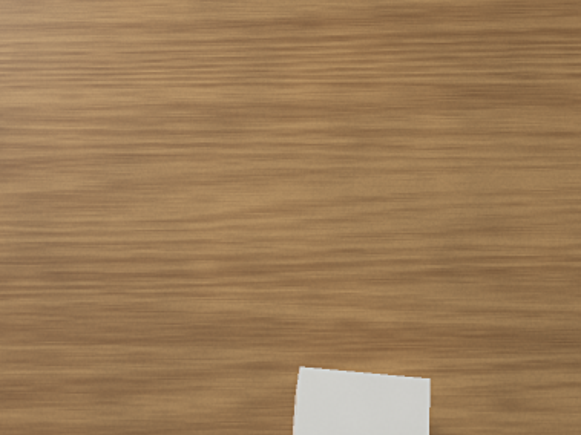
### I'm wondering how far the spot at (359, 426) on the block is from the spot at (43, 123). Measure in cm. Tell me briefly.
Just about 14.8 cm.

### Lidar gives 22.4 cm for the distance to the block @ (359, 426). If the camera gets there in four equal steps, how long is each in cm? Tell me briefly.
That comes to 5.6 cm.

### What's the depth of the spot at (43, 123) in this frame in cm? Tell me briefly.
The depth is 29.2 cm.

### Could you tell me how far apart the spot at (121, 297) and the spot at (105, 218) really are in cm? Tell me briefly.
2.8 cm

